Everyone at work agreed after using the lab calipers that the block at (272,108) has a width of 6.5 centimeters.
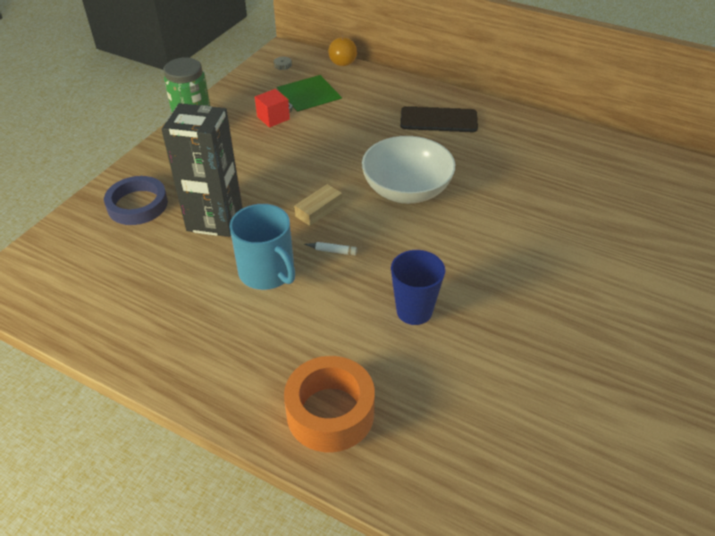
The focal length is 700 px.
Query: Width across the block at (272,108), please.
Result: The physical width of the block at (272,108) comes out to 6.5 centimeters.
